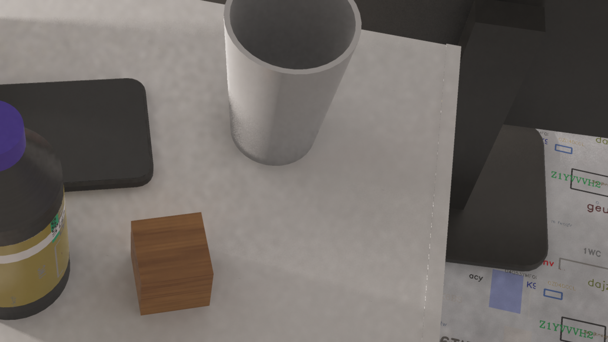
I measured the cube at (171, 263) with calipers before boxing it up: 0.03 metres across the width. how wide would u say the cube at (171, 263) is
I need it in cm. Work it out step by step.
Physical span = 3.0 cm (your figure)
Answer: 3.0 cm
